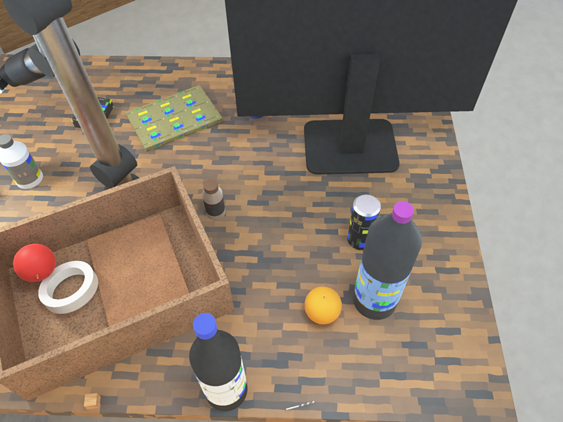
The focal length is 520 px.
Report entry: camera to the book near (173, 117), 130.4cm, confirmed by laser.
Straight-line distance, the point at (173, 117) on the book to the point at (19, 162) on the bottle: 37.1cm.
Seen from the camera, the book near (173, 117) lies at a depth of 130.4cm.
